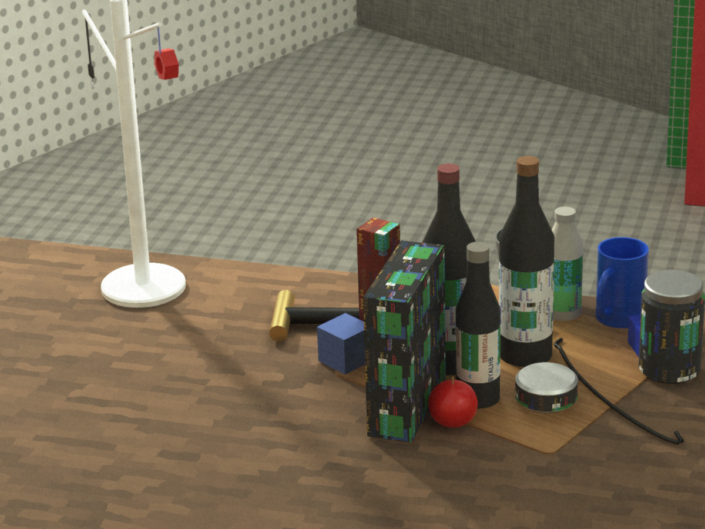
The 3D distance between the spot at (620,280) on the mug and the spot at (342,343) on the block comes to 0.42 meters.
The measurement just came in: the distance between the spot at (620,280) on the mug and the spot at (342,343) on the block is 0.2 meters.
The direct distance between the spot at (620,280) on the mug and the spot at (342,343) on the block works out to 0.2 meters.
